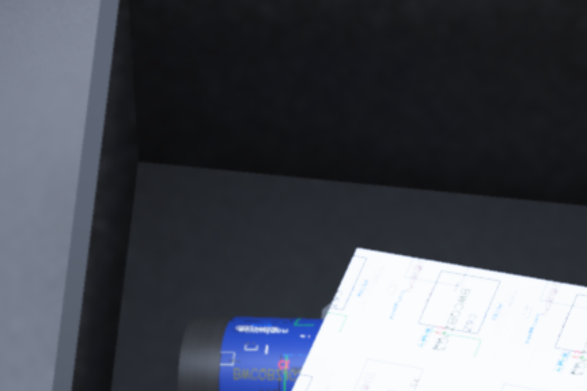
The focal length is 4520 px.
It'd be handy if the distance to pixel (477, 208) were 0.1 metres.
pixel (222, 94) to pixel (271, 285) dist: 0.1 metres.
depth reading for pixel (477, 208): 1.75 metres.
